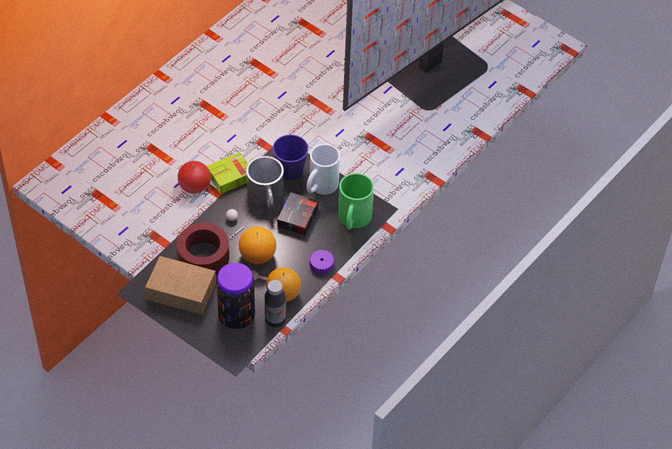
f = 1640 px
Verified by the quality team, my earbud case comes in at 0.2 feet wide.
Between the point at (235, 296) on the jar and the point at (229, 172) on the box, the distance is 1.4 feet.
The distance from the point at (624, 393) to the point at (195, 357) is 3.7 feet.
